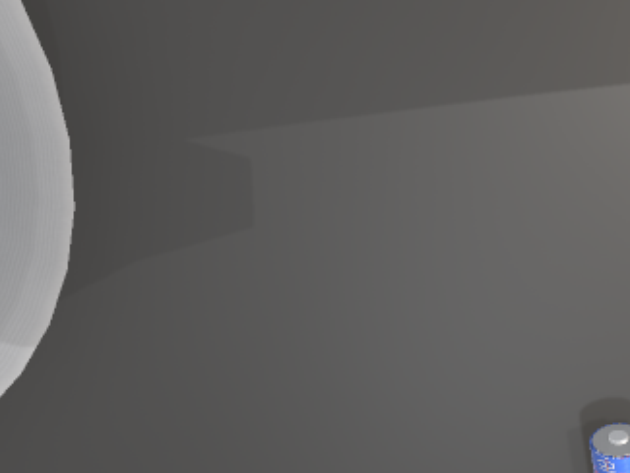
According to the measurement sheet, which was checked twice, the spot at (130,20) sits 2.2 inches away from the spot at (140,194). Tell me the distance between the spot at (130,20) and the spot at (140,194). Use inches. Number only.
2.2
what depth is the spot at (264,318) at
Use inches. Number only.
12.9
